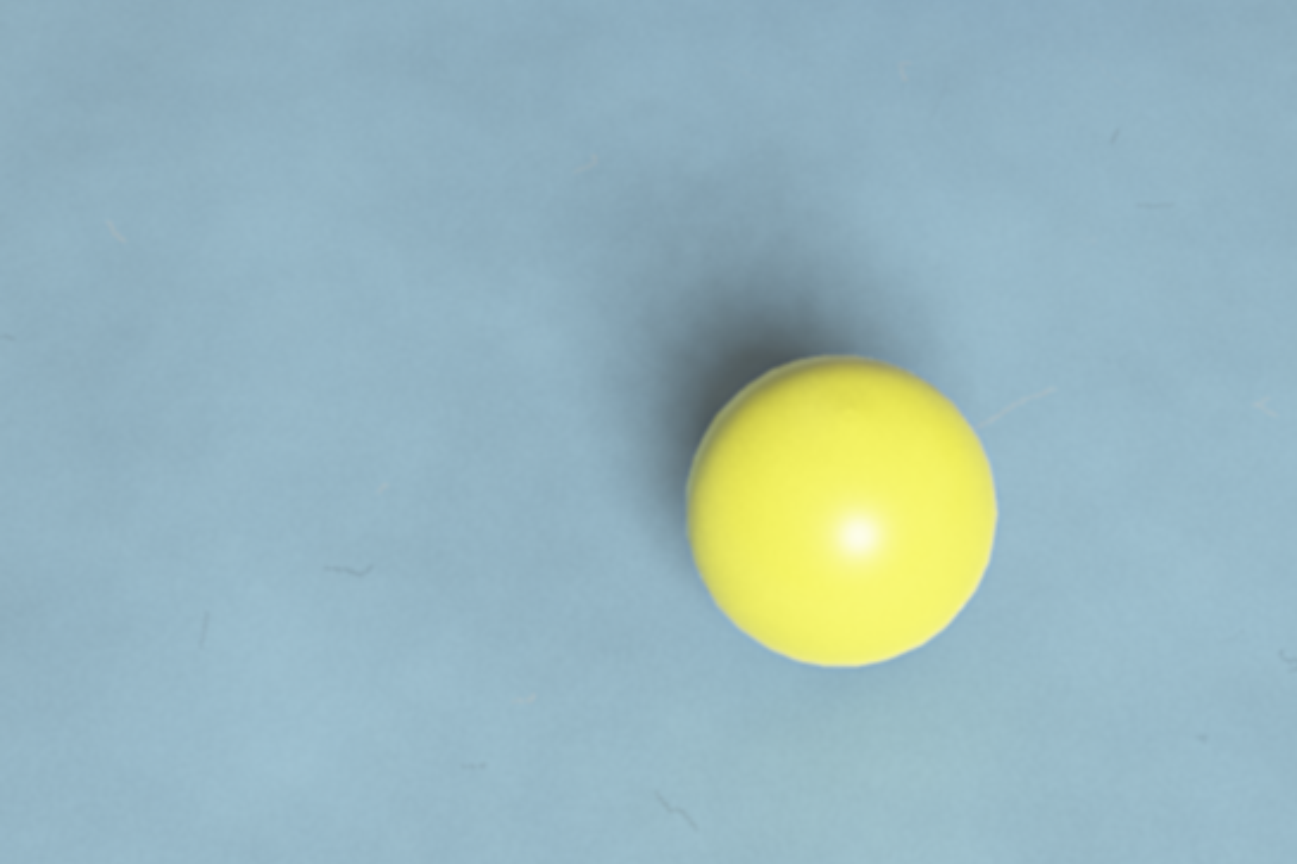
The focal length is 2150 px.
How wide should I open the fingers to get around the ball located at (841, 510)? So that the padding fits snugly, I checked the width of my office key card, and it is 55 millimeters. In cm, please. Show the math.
Depth ≈ 26.8 cm
Edge pixels: (688, 510), (995, 510)
Size in the image = 995 − 688 = 307 px
Physical size = depth × size in the image ÷ focal length = 26.8 × 307 ÷ 2150 = 3.8 cm
